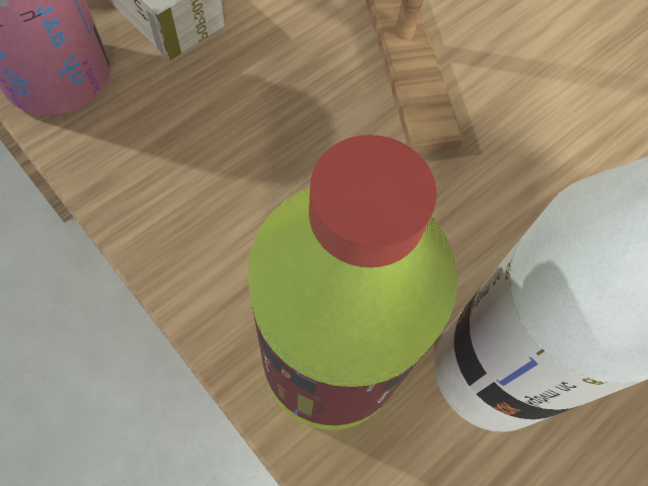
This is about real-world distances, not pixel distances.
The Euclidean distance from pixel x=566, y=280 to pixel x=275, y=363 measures 9.9 cm.
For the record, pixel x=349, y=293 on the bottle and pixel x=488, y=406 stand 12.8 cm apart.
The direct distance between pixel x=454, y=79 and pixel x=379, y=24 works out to 5.7 cm.
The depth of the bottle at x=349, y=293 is 15.9 cm.
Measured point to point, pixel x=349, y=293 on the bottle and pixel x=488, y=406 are 12.8 cm apart.
